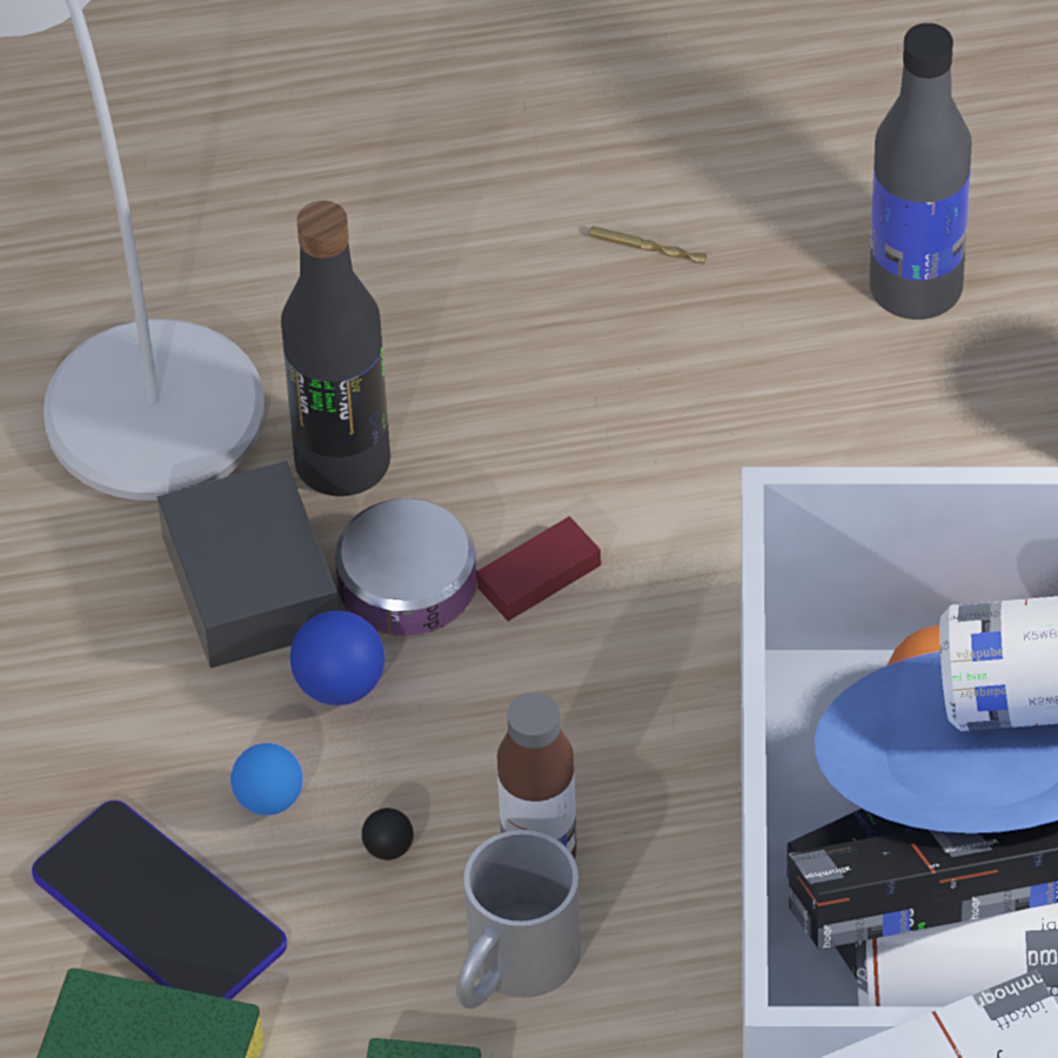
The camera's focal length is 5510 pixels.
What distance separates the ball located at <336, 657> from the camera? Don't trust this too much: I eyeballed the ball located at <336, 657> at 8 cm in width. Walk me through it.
Actual span ~ 5.5 cm
Endpoints: (290, 658), (383, 658)
Span in the image = 383 - 290 = 93 px
Distance from the camera = focal length * actual span / span in the image = 5510 * 5.5 / 93 = 325.9 cm
